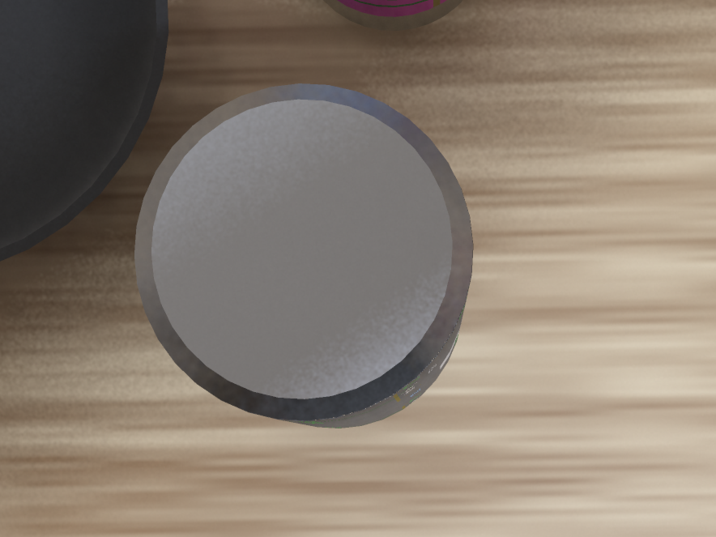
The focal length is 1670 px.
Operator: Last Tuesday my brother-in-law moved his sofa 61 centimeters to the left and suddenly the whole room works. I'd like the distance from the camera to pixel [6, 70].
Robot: Roughly 44.8 centimeters
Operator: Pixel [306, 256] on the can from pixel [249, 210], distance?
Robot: Roughly 1.4 centimeters
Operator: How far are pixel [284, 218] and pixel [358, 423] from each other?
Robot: Roughly 9.2 centimeters
